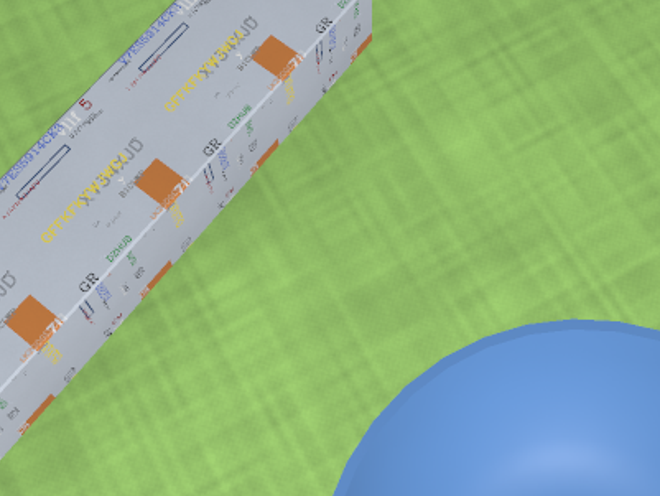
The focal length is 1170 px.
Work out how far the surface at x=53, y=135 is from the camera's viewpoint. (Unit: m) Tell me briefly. Maybe 0.366 m.
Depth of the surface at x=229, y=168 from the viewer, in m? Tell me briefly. Around 0.38 m.
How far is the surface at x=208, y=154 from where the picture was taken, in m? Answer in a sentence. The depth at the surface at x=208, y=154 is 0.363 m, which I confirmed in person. The stated value is 0.363 m.
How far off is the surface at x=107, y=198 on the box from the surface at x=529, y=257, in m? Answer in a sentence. I get 0.139 m.
